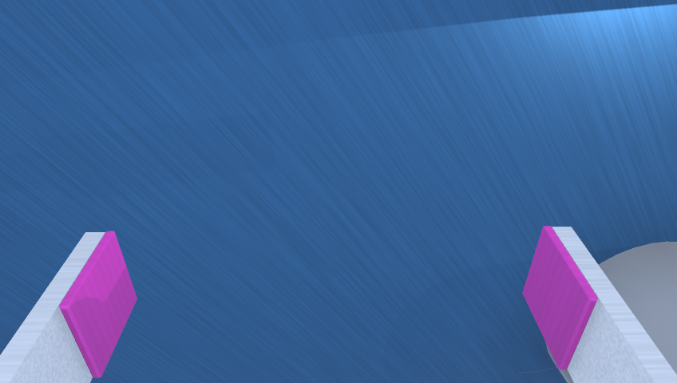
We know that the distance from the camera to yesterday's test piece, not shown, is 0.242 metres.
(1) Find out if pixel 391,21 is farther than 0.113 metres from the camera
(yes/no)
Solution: Yes
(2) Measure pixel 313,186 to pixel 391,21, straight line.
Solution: About 0.063 metres, straight-line.
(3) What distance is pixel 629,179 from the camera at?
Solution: 0.188 metres or so.
